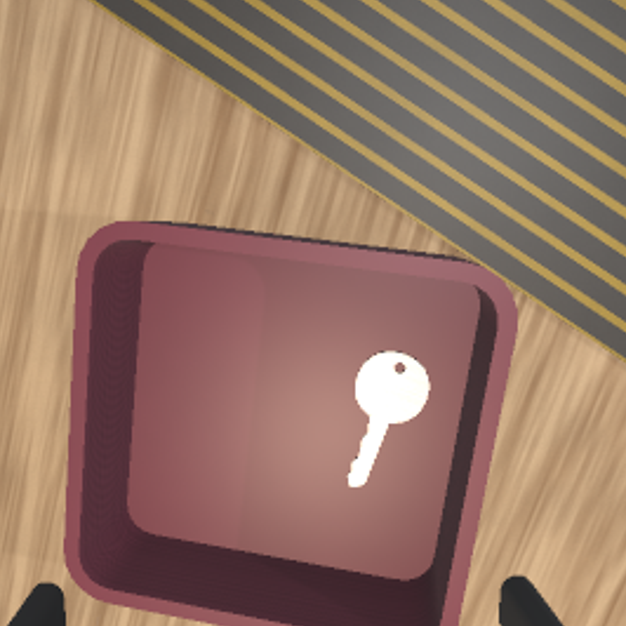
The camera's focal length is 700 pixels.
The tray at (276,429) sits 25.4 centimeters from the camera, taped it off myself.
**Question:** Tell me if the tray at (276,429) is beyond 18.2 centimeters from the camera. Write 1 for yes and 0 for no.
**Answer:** 1

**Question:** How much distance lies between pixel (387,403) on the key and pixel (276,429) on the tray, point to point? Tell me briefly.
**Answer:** I get 4.2 centimeters.

